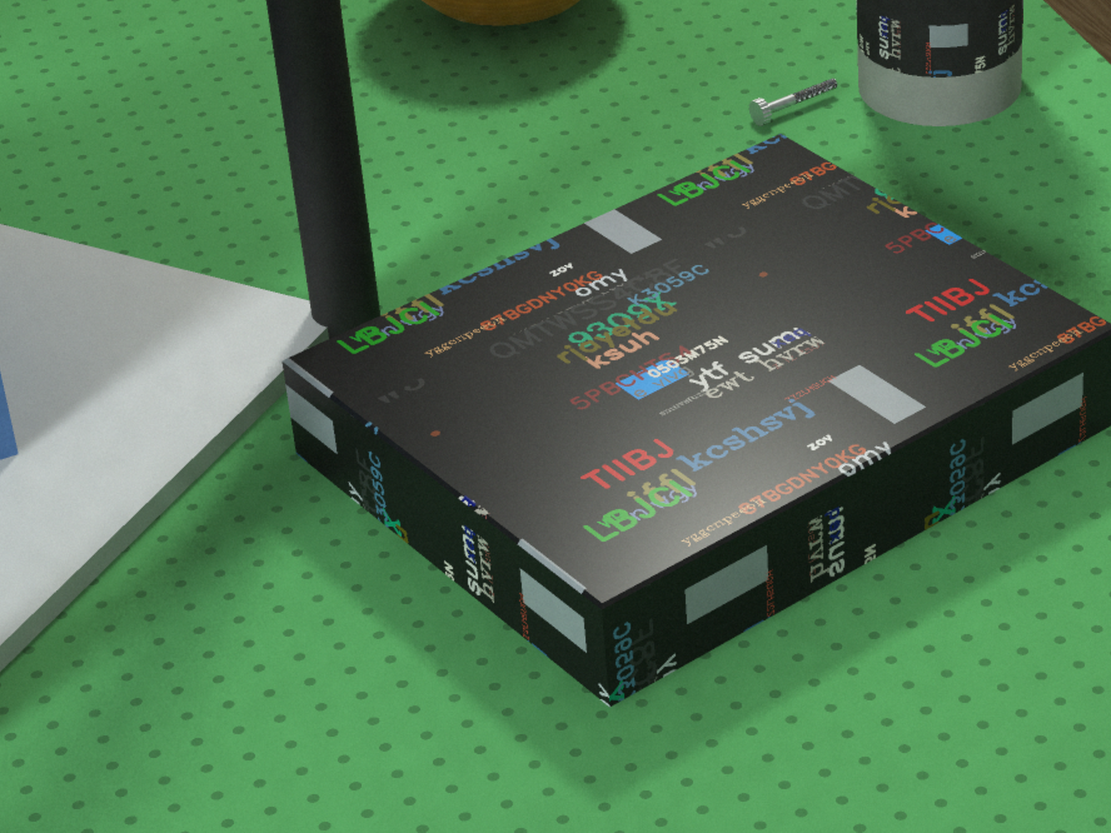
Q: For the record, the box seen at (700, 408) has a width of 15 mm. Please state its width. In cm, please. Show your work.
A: 15 mm can't be right, so I'll go by the picture.
Depth ≈ 68.4 cm
Edge pixels: (417, 550), (967, 241)
Apparent span = √((967 − 417)² + (550 − 241)²) = 631 px
Focal length ≈ 3010 px
Real span = depth × apparent span / focal length = 68.4 × 631 / 3010 = 14.3 cm
